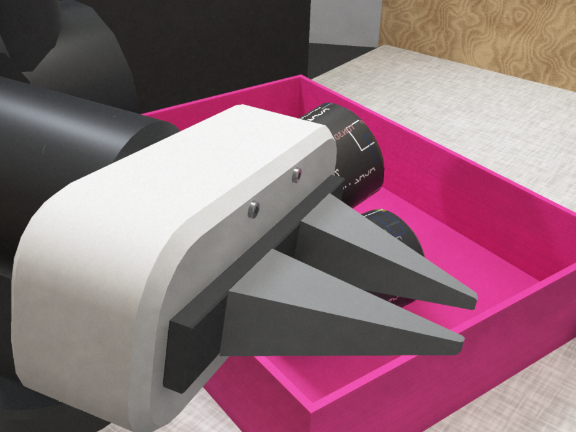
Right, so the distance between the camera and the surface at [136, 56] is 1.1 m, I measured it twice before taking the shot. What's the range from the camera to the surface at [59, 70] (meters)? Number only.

0.445

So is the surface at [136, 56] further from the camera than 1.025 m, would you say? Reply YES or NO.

YES

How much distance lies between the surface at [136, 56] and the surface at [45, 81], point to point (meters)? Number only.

0.685

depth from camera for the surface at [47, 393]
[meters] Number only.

0.214

